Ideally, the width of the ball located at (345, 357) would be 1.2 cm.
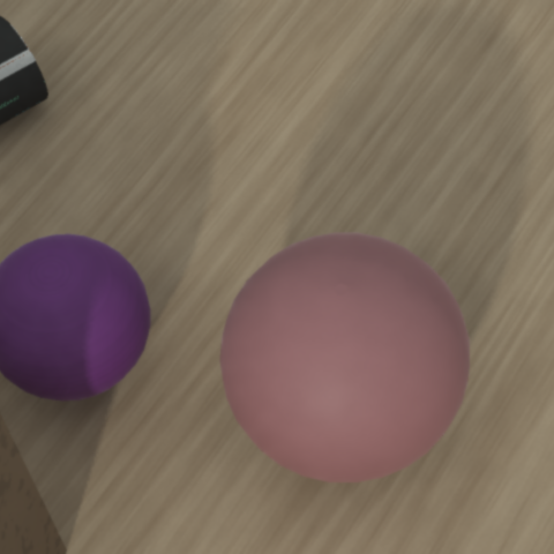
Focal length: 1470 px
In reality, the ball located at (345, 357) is 5.5 cm wide.
